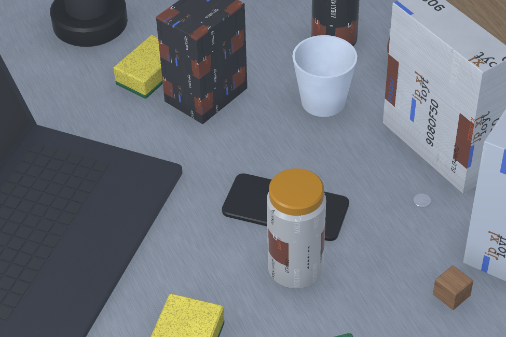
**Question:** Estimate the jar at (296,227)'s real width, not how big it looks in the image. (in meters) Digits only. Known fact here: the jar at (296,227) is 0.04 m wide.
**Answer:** 0.04

